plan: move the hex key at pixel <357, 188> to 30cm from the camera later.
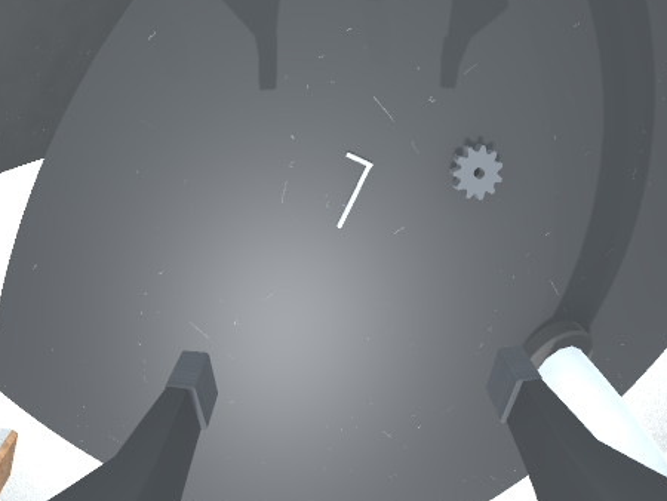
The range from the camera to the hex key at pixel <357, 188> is 24cm.
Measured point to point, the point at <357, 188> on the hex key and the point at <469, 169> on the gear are 8cm apart.
